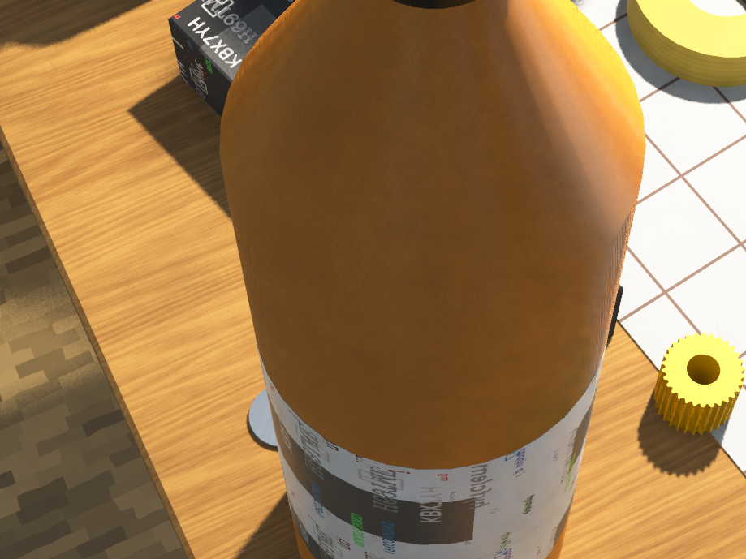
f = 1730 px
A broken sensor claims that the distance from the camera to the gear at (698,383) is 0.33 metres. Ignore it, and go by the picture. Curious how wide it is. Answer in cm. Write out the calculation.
Depth ≈ 55.9 cm
Endpoints: (660, 369), (737, 397)
Size in pixels = √((737 − 660)² + (397 − 369)²) = 82 px
True size = depth × size in pixels ÷ focal length = 55.9 × 82 ÷ 1730 = 2.6 cm
